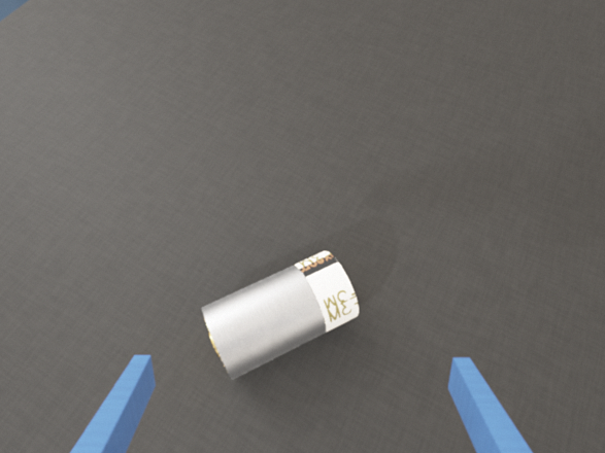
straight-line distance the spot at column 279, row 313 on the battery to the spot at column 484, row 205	137 millimeters
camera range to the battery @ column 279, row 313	170 millimeters
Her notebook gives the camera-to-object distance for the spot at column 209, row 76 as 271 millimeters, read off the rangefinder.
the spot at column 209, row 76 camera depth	271 millimeters
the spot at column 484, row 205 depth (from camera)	236 millimeters
